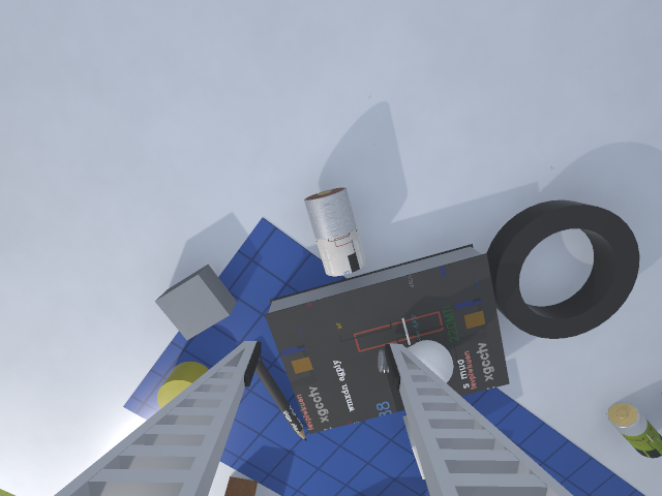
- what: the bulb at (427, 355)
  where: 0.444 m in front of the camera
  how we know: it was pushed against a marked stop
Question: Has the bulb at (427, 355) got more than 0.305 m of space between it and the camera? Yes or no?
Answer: Yes

